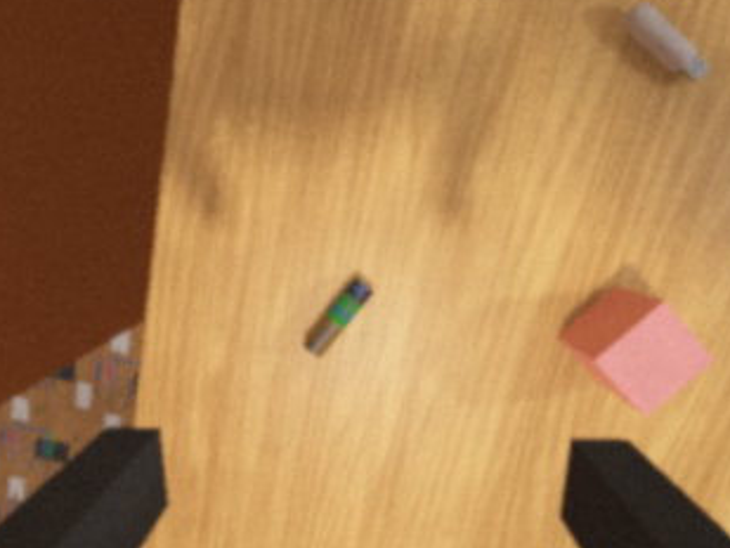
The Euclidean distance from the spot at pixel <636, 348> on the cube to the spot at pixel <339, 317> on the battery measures 15.5 cm.
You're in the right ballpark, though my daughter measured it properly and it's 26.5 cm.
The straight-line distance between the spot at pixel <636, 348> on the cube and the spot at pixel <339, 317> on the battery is 26.5 cm.
